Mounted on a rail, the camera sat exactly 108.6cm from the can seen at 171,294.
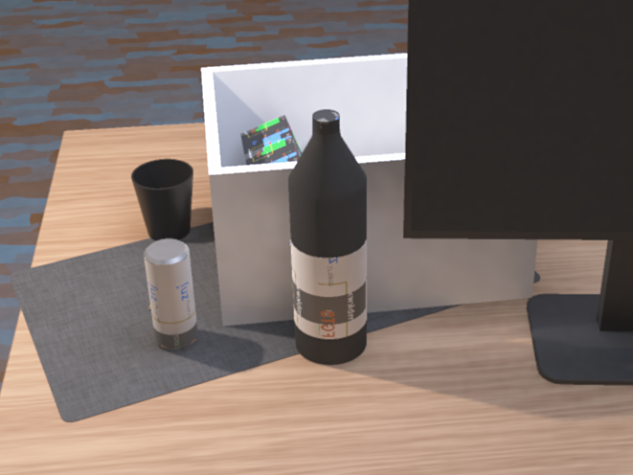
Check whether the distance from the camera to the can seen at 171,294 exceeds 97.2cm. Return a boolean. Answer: True
